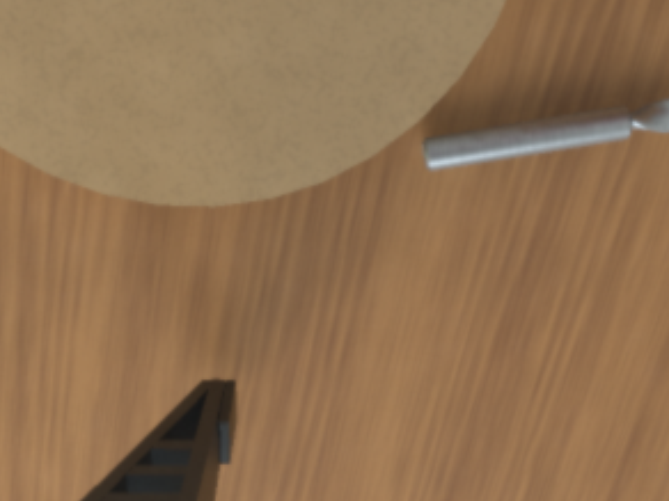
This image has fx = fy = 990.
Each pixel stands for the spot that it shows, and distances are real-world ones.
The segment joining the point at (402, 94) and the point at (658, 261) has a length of 0.05 m.
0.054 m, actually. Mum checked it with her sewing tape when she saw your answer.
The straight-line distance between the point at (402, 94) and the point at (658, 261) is 0.054 m.
